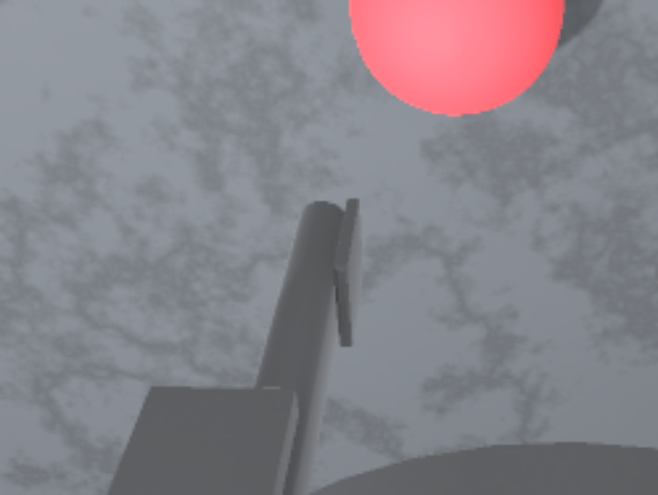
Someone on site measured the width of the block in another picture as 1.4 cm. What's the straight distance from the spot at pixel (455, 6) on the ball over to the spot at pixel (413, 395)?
Approx. 22.5 cm.
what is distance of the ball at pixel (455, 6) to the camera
Approx. 23.5 cm.
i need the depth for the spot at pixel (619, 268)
Approx. 35.8 cm.
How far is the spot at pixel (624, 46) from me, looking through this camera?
Approx. 30 cm.
